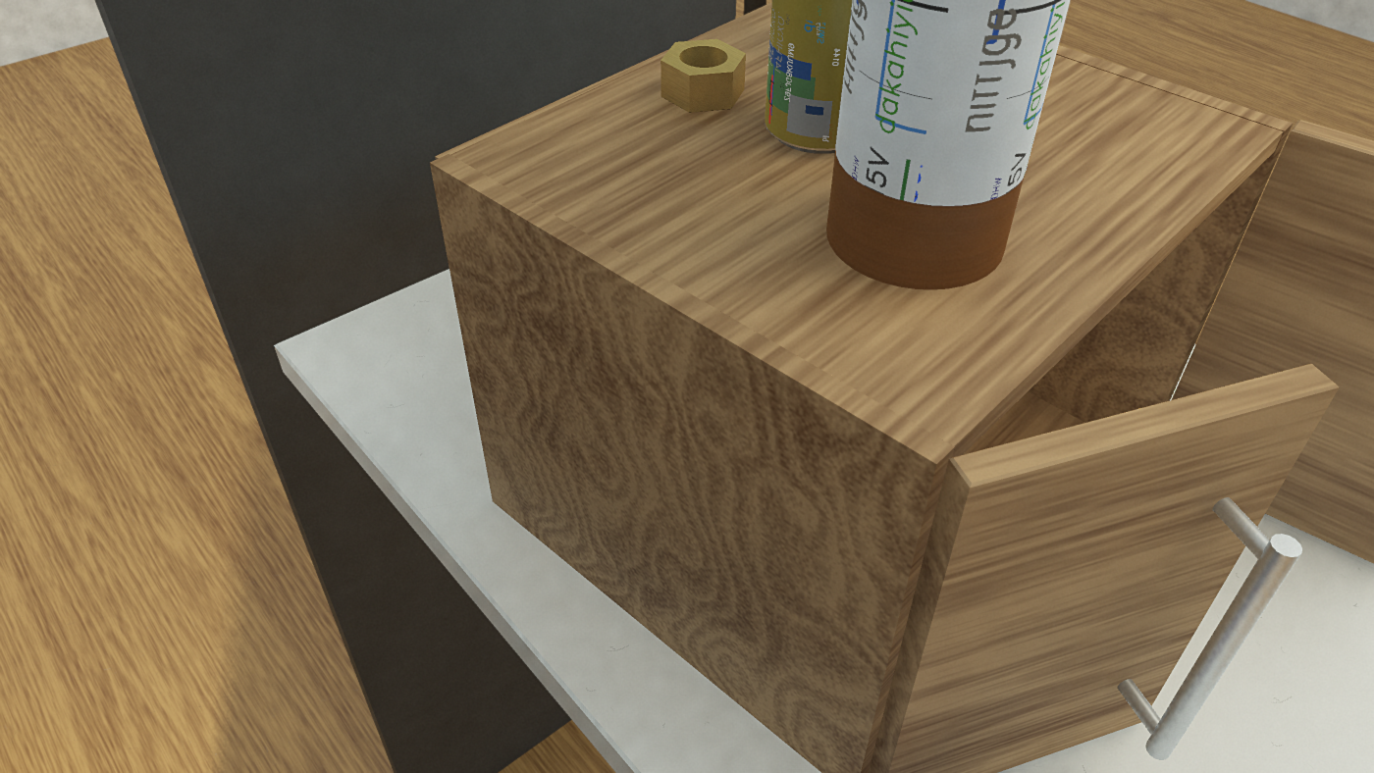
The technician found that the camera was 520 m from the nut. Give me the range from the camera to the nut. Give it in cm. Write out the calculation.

520 m can't be right, so I'll go by the picture.
Physical size ≈ 4.2 cm
Opposite edges: (660, 76), (744, 76)
Size in the image = 744 - 660 = 84 px
Focal length ≈ 1040 px
Depth = focal length · physical size / size in the image = 1040 · 4.2 / 84 = 52.0 cm
